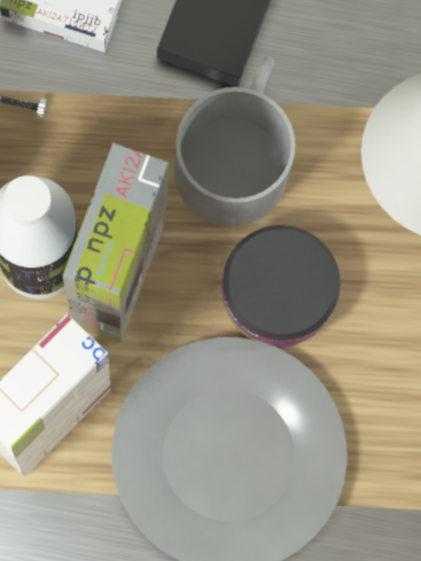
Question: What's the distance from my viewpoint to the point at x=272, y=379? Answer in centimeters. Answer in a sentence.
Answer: The distance between the lens and the point at x=272, y=379 is 152 centimetres.

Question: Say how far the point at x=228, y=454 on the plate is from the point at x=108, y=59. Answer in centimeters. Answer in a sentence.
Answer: A straight line from the point at x=228, y=454 on the plate to the point at x=108, y=59 would be 31 centimetres long.

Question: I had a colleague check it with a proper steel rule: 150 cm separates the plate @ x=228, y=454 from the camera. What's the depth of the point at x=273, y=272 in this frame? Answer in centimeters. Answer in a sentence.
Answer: The point at x=273, y=272 is at a depth of 150 centimetres.

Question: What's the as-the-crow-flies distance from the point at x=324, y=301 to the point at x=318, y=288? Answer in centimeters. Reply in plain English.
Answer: Straight-line distance, the point at x=324, y=301 to the point at x=318, y=288: 1 centimetre.

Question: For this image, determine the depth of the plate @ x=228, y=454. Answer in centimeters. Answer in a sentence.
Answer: The range from the camera to the plate @ x=228, y=454 is 150 centimetres.

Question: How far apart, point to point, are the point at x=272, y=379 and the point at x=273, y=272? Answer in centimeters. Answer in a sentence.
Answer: The 3D distance between the point at x=272, y=379 and the point at x=273, y=272 comes to 8 centimetres.

